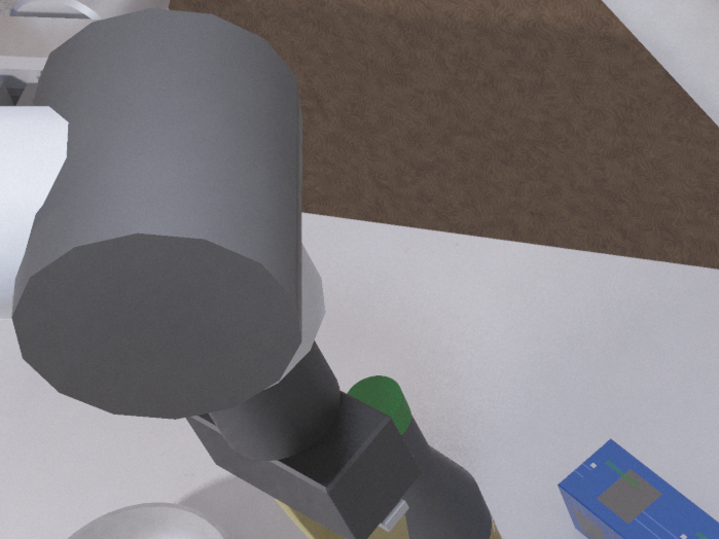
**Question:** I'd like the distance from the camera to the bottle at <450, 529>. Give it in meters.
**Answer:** 1.4 metres

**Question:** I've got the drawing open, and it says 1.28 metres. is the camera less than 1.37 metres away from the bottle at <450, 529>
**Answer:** yes

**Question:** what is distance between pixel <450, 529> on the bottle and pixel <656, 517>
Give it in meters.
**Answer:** 0.14 metres

